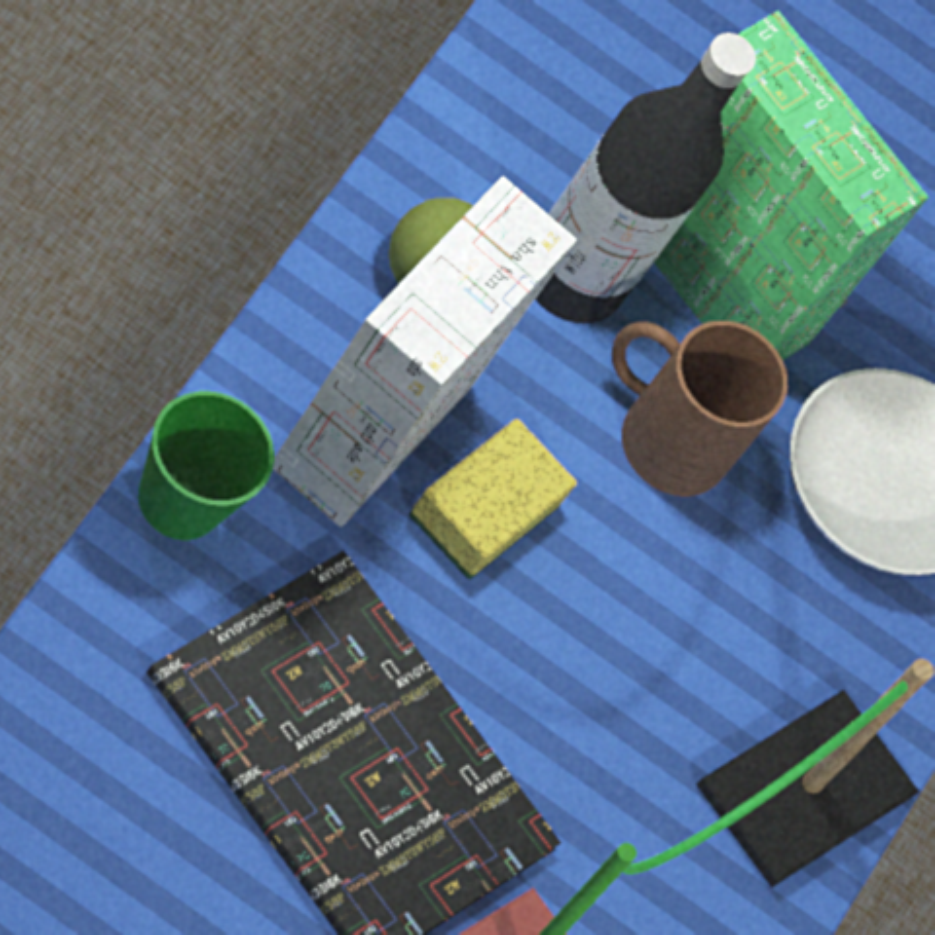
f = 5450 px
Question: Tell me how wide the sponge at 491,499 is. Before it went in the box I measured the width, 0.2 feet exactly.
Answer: 0.2 feet

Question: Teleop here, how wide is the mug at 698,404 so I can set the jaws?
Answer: 0.3 feet

